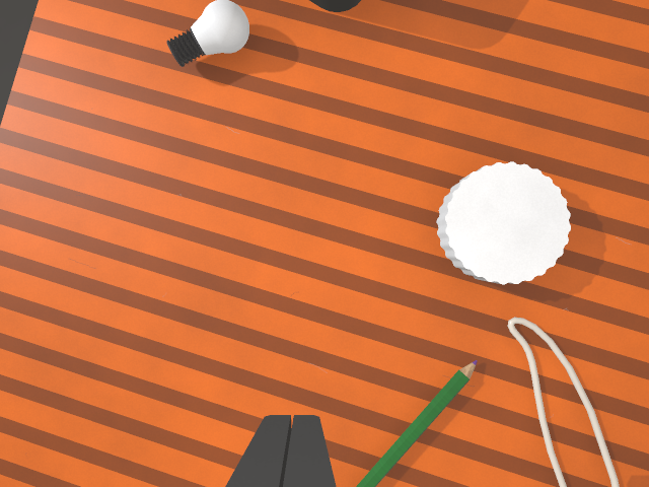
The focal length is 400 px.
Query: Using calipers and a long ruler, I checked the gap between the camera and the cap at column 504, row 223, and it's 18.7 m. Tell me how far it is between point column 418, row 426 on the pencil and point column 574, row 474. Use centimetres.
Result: About 8.1 cm, straight-line.
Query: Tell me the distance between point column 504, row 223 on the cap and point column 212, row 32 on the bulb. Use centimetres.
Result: Looks like 16.5 cm.
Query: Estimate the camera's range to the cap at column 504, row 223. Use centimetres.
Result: It looks closer to 18.7 cm, so I'd double-check that 18.7 m.
